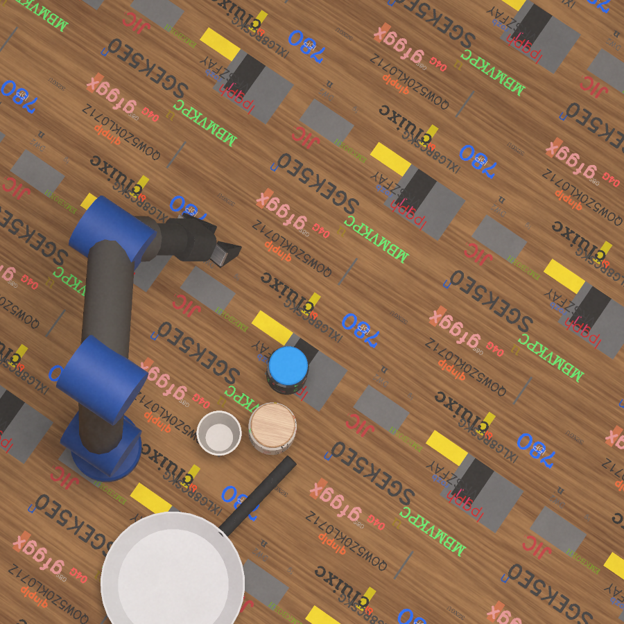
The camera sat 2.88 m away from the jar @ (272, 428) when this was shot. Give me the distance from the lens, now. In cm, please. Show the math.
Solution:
Depth = 288.0 cm (from the question)
So the depth is 288.0 cm.
